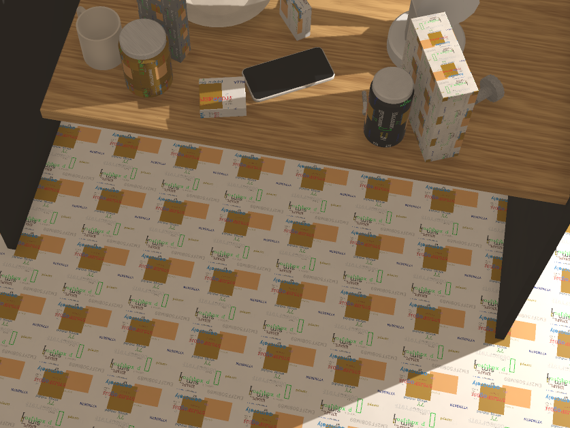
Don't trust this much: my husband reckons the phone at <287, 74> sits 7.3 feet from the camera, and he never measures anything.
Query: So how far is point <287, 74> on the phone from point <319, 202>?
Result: Roughly 2.1 feet.
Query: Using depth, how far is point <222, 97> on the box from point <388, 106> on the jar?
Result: Roughly 1 foot.
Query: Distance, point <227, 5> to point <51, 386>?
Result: Roughly 3 feet.
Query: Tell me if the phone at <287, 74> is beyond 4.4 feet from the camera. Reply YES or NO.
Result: YES.
